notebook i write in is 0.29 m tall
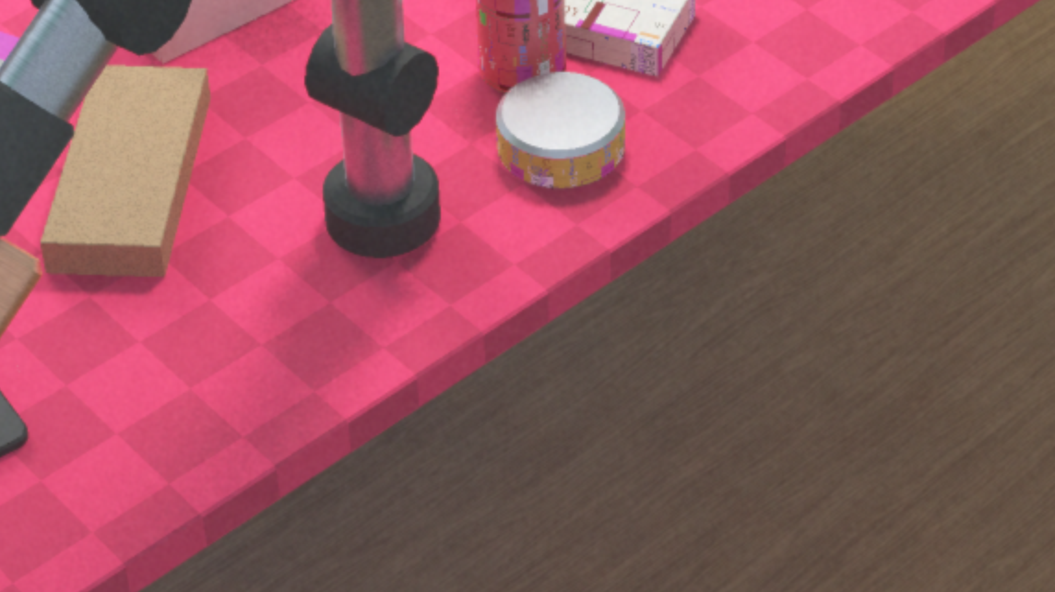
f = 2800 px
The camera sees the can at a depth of 1.8 m.
